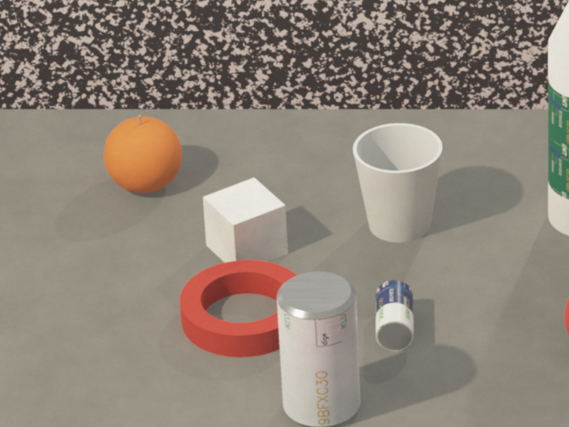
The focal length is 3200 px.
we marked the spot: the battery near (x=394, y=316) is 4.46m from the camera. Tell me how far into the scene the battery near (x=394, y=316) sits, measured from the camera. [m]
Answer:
The range from the camera to the battery near (x=394, y=316) is 4.46m.
